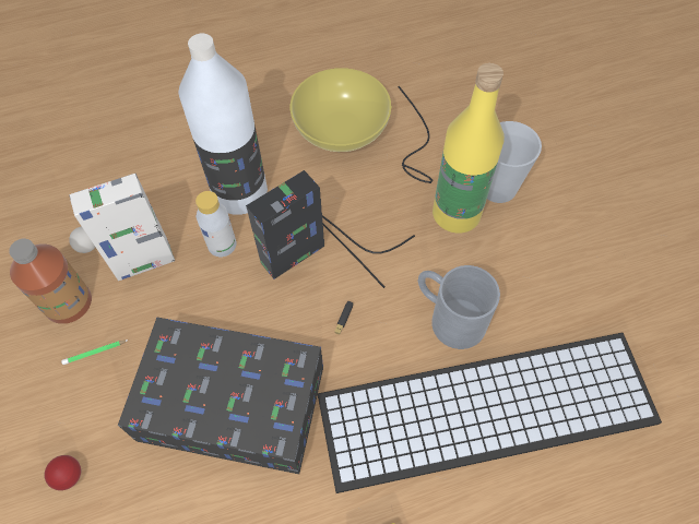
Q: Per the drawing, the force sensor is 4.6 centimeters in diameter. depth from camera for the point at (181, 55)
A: 122.5 centimeters.
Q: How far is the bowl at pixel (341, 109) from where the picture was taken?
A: 115.5 centimeters.
